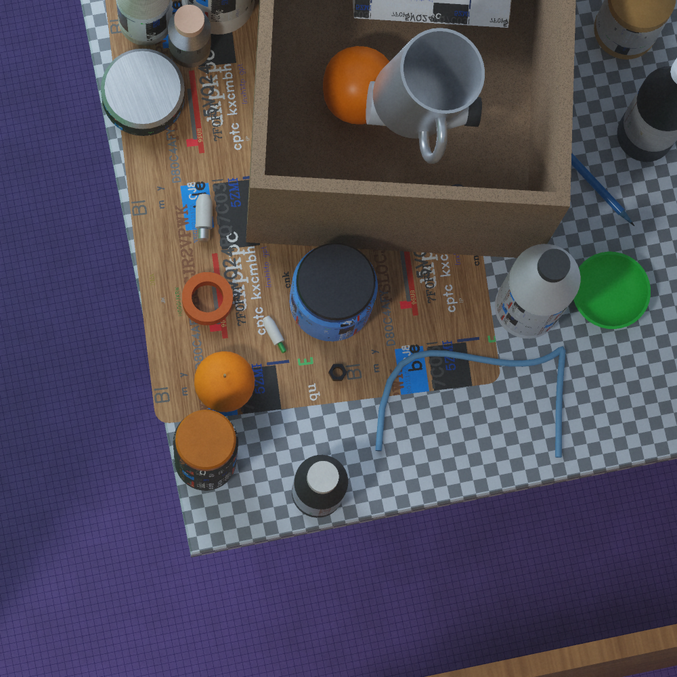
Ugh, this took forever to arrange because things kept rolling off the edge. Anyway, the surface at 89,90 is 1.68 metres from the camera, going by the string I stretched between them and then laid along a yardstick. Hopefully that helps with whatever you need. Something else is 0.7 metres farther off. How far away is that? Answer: It works out to 2.38 metres.
